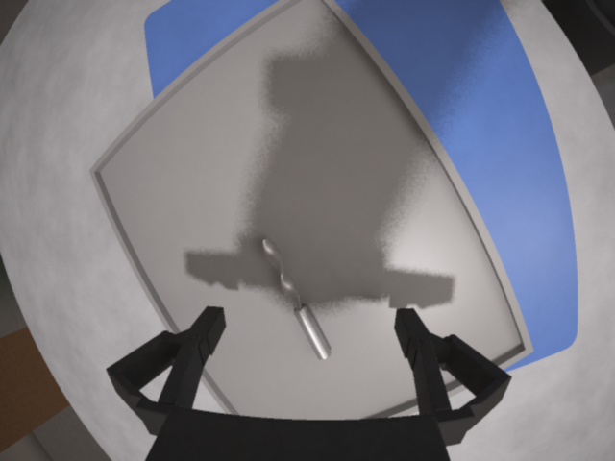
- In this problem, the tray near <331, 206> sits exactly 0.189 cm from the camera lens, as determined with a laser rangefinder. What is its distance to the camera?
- About 0.189 meters, going by the photo. Is 0.189 cm a typo?
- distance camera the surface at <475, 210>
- ~0.163 meters.
